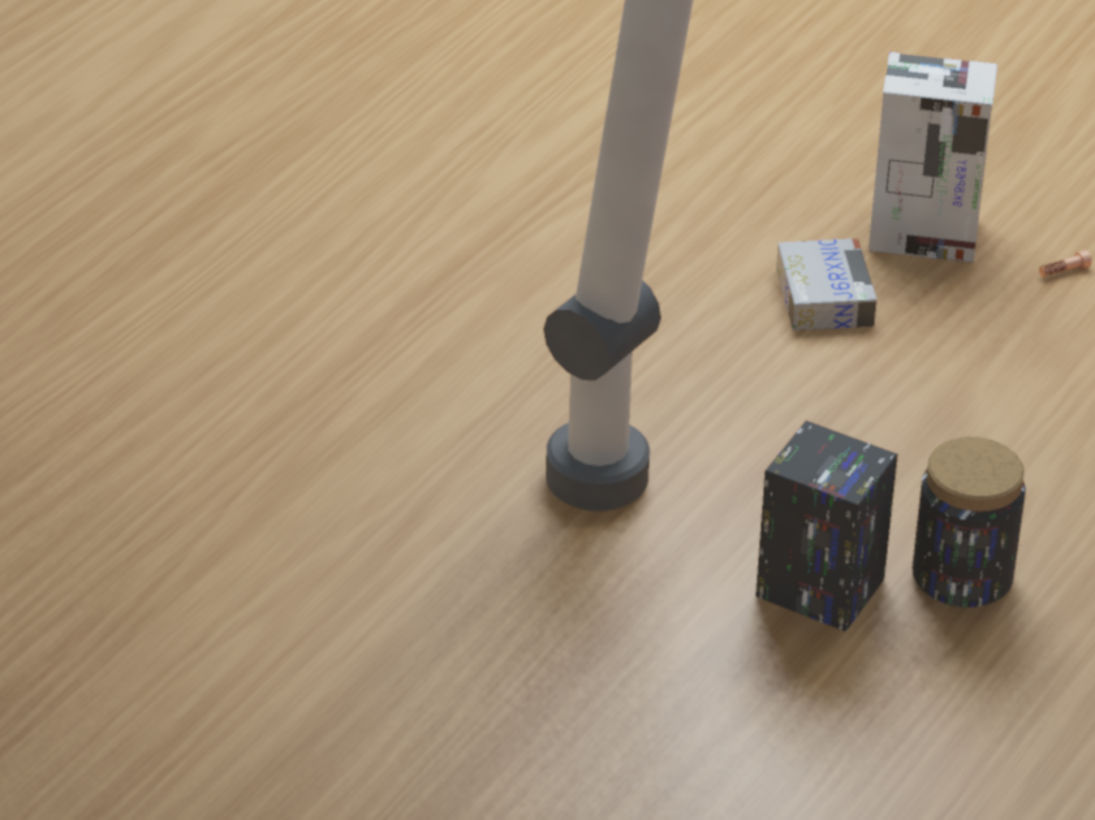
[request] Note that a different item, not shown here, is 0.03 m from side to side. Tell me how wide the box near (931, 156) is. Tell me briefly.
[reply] Just about 0.09 m.
